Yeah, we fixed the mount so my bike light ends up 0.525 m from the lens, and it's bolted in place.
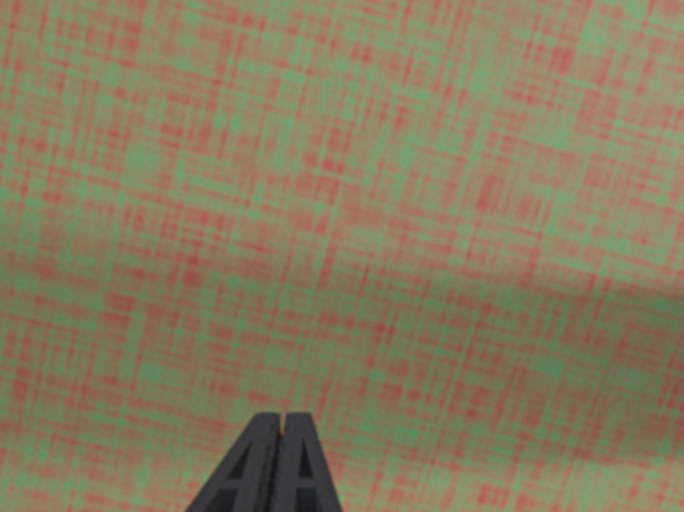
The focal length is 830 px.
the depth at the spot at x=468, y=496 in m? Approximately 0.405 m.
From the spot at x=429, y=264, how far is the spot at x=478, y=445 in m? Approximately 0.094 m.
